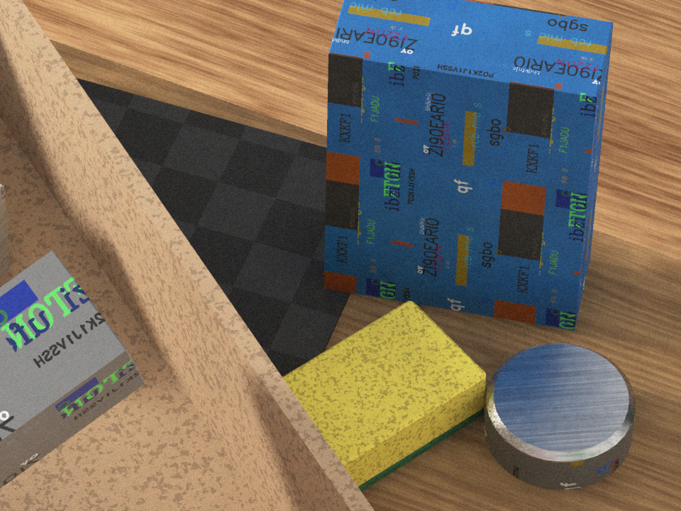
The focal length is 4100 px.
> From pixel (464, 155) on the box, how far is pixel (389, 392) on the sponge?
~0.14 meters
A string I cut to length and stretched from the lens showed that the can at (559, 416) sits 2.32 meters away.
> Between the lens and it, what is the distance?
2.32 meters
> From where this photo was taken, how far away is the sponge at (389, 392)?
~2.32 meters
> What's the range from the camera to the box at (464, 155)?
~2.3 meters
